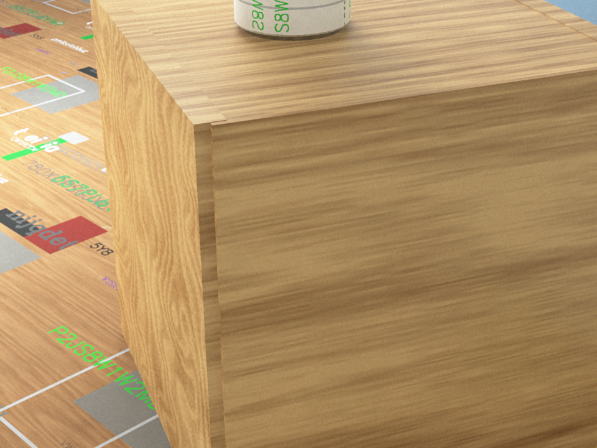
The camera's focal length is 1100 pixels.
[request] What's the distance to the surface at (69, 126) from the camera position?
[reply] 1.31 meters
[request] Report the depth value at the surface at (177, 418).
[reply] 0.736 meters
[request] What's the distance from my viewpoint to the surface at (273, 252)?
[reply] 0.601 meters
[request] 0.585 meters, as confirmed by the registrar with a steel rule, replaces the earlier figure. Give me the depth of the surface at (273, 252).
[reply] 0.585 meters
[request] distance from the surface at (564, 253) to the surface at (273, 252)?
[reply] 0.188 meters
